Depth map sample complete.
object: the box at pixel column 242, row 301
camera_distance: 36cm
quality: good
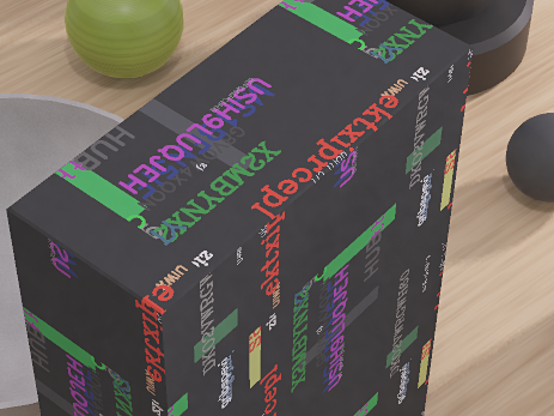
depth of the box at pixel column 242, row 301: 36cm.
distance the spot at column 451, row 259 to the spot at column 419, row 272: 11.4cm.
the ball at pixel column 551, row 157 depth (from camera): 54.8cm.
